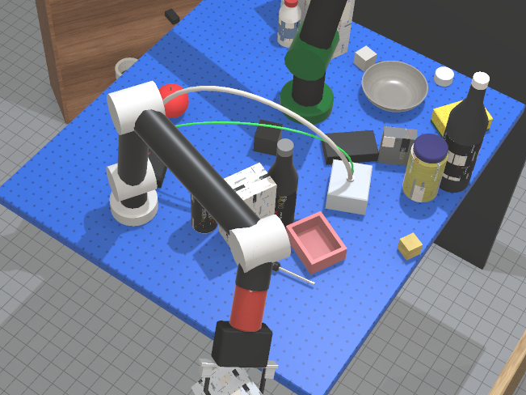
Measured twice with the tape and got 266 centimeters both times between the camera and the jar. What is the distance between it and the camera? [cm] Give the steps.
Depth ≈ 266.0 cm (from the question)
There's nothing to calculate: the depth is 266.0 cm.
